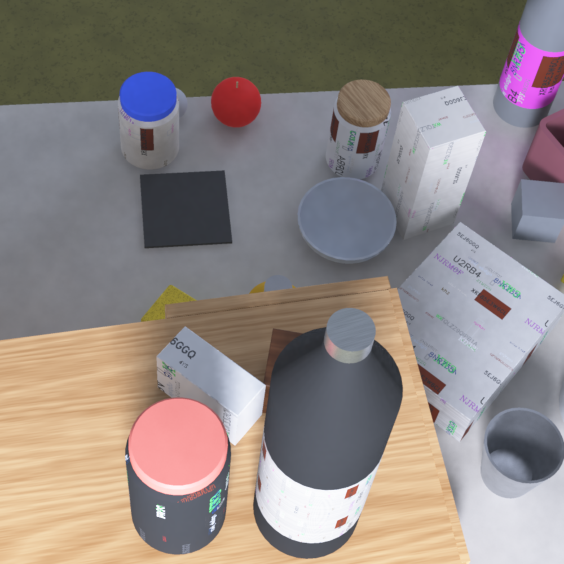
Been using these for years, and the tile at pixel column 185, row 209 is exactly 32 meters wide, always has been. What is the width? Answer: That 32 meters doesn't fit this picture. I'd estimate 0.106 meters.
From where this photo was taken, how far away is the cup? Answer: Roughly 1.368 meters from the viewpoint.
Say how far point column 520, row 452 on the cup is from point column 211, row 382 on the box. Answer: Close to 0.514 meters.
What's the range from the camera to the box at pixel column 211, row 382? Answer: The depth is 0.987 meters.
